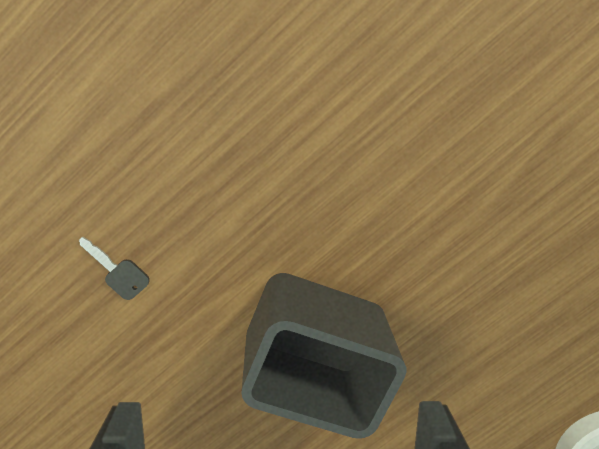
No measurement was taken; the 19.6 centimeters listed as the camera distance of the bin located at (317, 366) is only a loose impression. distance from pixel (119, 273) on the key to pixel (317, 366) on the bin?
17.6 centimeters
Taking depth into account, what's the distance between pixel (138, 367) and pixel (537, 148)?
35.9 centimeters
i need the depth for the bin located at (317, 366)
44.9 centimeters
